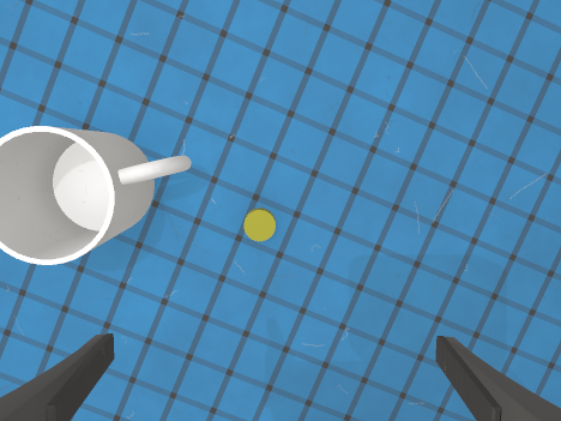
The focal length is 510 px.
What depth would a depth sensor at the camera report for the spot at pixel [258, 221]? 37.4 centimetres
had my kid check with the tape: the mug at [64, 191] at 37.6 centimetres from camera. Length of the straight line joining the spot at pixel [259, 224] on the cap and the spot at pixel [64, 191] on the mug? 14.5 centimetres
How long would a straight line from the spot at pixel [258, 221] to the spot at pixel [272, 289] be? 5.7 centimetres
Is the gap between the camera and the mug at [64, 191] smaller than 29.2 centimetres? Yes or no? No
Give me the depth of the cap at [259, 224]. 37.4 centimetres
